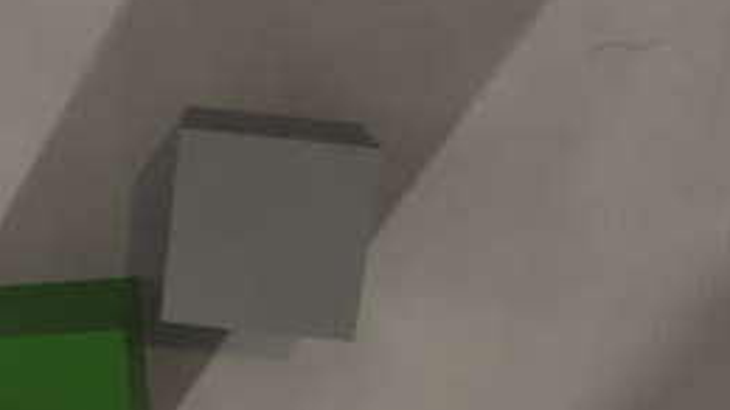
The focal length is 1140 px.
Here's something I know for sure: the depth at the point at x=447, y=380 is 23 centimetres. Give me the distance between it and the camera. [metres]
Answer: 0.23
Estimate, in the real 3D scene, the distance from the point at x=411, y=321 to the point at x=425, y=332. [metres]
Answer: 0.004
